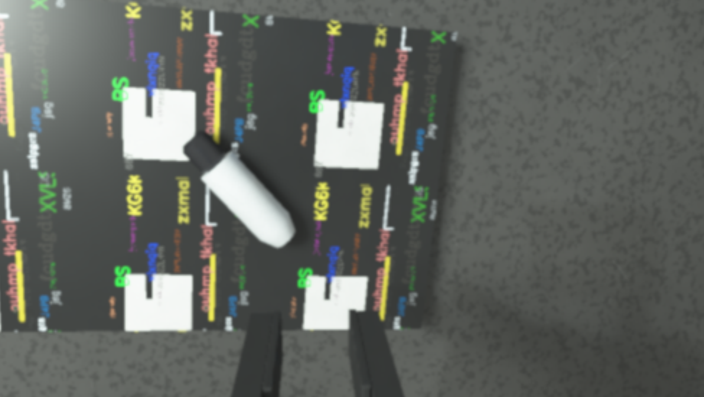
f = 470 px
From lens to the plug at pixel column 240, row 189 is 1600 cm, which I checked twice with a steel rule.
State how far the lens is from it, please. That 1600 cm doesn't fit this picture. I'd estimate 17.6 cm.
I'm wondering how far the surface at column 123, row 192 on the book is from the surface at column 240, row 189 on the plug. 4.9 cm
